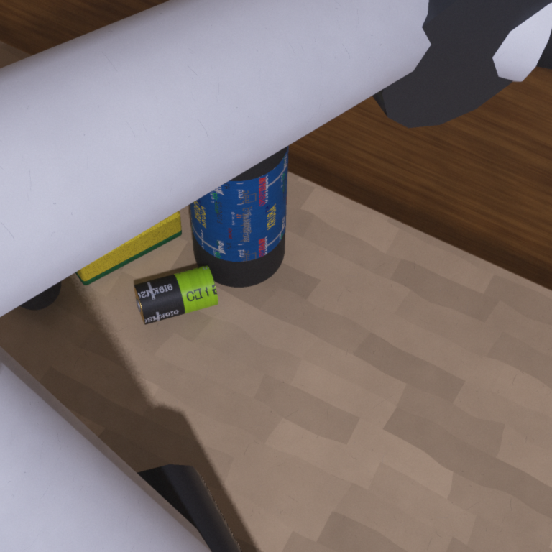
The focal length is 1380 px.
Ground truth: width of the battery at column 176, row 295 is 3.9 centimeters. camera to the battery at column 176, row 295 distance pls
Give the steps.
True span = 3.9 cm (given)
Edge pixels: (170, 274), (181, 314)
Apparent span = √((181 − 170)² + (314 − 274)²) = 41 px
Depth = focal length × true span ÷ apparent span = 1380 × 3.9 ÷ 41 = 131.3 cm
